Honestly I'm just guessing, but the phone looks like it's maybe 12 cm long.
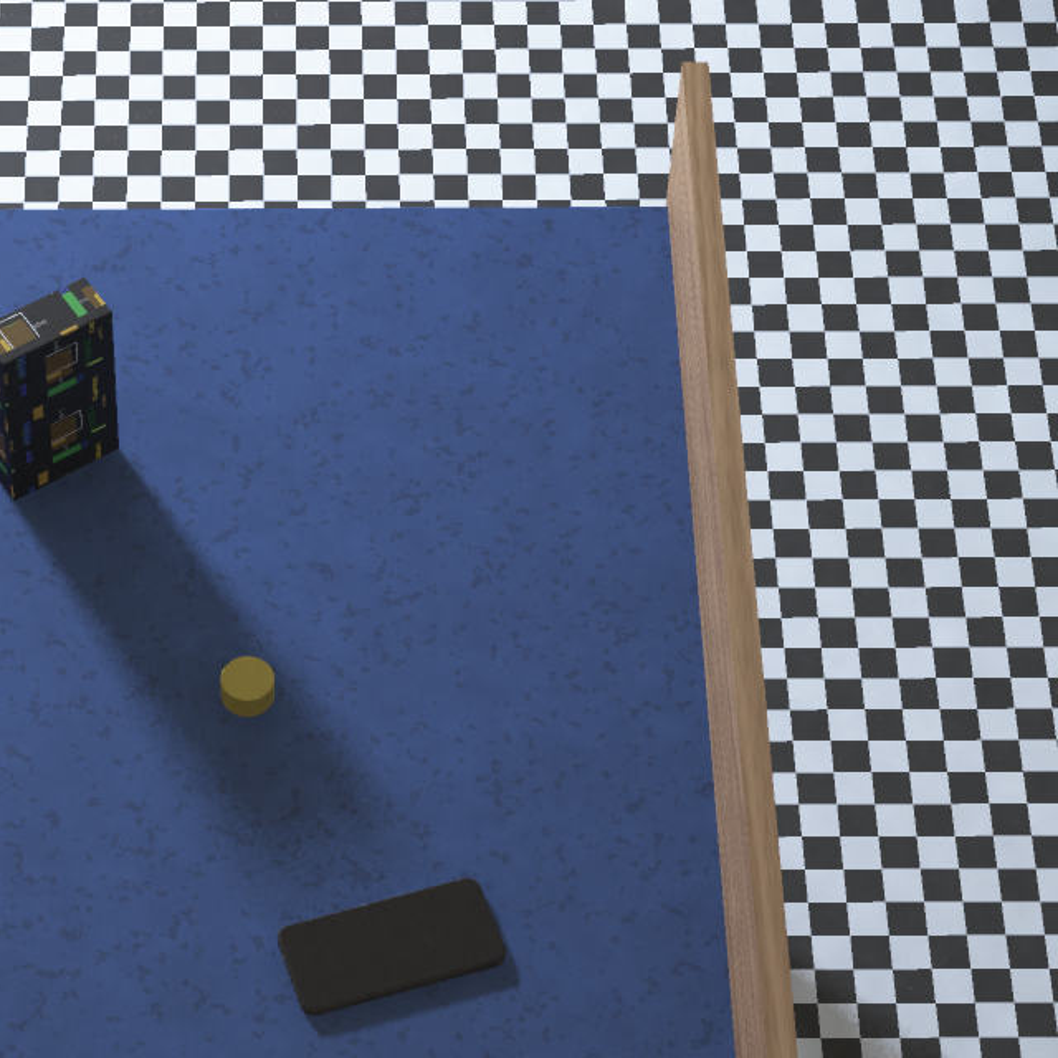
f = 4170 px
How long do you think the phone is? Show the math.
Depth ~ 285.4 cm
Edge pixels: (289, 973), (493, 918)
Size in pixels = sqrt((493 - 289)**2 + (973 - 918)**2) = 211 px
Actual size = depth * size in pixels / focal length = 285.4 * 211 / 4170 = 14.4 cm
